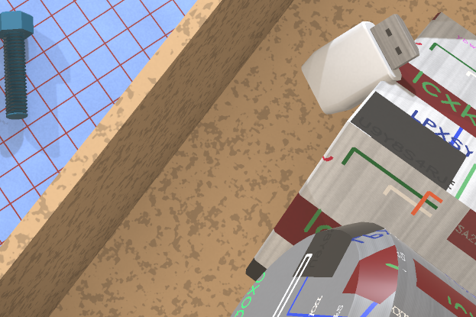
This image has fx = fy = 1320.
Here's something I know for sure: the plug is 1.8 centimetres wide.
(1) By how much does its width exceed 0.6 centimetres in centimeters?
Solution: 1.2 centimetres
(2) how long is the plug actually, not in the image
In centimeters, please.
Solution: Approx. 3.4 centimetres
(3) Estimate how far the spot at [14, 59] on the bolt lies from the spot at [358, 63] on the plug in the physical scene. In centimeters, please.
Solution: Approx. 13.7 centimetres
